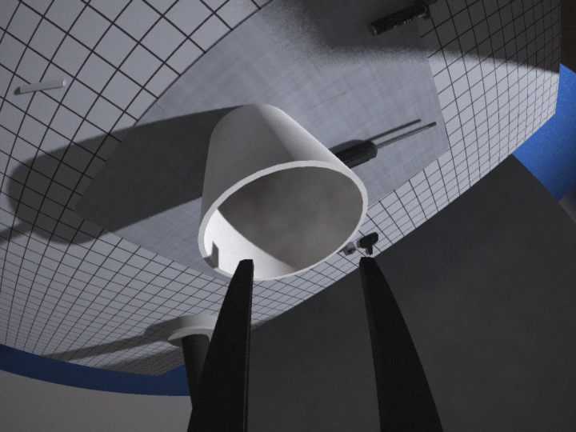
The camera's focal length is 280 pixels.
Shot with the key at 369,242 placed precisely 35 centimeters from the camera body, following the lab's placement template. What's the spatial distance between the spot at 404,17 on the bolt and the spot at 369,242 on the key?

26.7 centimeters

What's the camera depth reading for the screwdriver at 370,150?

21.6 centimeters

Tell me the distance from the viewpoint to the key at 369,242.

35 centimeters

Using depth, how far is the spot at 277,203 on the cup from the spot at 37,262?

25.5 centimeters

